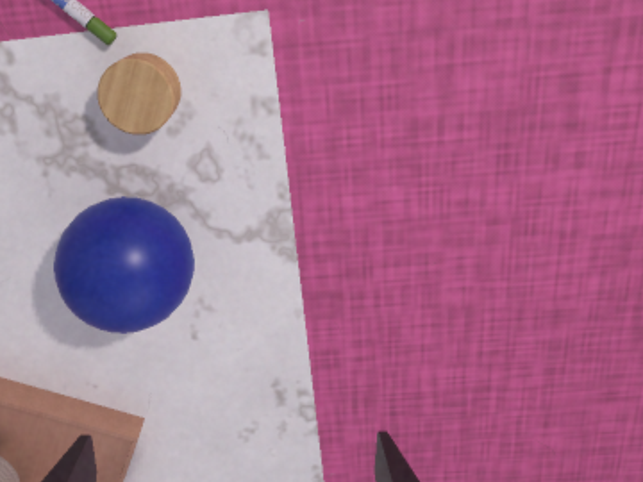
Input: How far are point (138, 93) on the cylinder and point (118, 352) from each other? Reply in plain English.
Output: Going straight from point (138, 93) on the cylinder to point (118, 352) covers 162 millimetres.
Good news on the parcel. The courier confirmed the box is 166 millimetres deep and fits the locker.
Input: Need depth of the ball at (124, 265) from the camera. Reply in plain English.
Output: The ball at (124, 265) sits 263 millimetres from the camera.
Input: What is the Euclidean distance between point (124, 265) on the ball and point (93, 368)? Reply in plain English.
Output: The segment joining point (124, 265) on the ball and point (93, 368) has a length of 127 millimetres.
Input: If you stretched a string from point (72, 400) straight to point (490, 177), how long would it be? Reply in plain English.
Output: Going straight from point (72, 400) to point (490, 177) covers 276 millimetres.
